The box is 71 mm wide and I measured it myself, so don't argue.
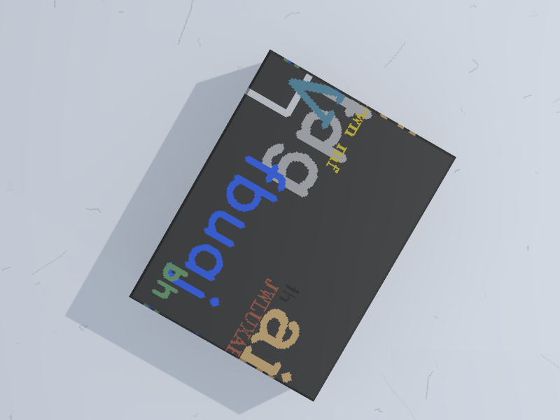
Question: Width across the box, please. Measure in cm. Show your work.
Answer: Physical size ≈ 7.1 cm (given)
There's nothing to calculate: the width is 7.1 cm.
